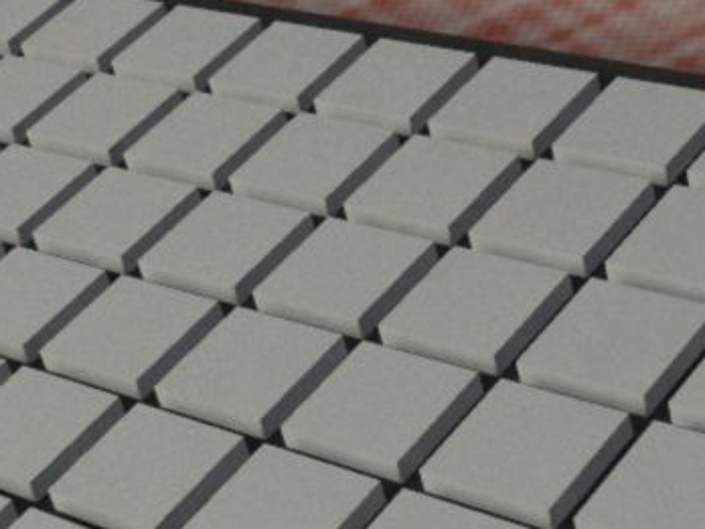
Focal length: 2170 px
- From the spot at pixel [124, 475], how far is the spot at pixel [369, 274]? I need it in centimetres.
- 4 centimetres.
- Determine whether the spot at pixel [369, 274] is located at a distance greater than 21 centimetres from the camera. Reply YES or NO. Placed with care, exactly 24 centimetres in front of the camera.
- YES.
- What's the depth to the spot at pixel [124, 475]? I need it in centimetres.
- 22 centimetres.
